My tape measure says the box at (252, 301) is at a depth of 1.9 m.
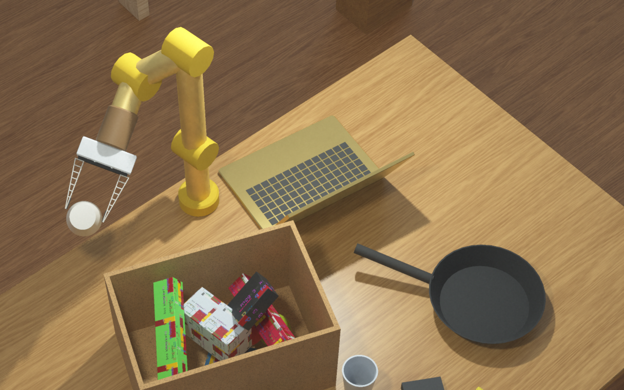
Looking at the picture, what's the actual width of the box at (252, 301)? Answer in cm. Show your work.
Depth = 190.0 cm (from the question)
Endpoints: (236, 320), (268, 282)
Size in pixels = √((268 − 236)² + (320 − 282)²) = 50 px
Focal length ≈ 1230 px
Physical size = depth × size in pixels ÷ focal length = 190.0 × 50 ÷ 1230 = 7.7 cm
